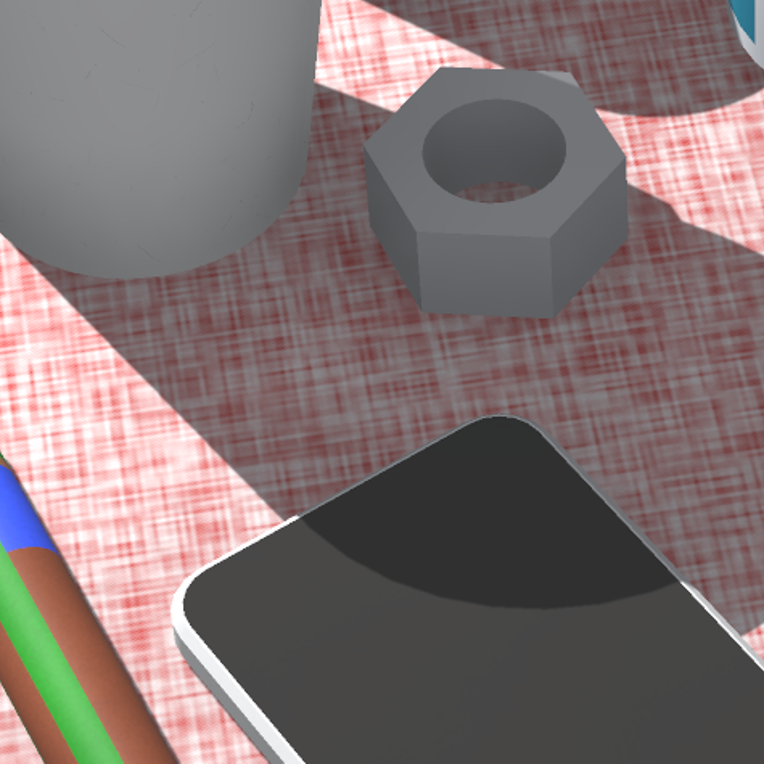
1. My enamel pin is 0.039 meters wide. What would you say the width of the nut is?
0.044 meters
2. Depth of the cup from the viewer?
0.708 meters
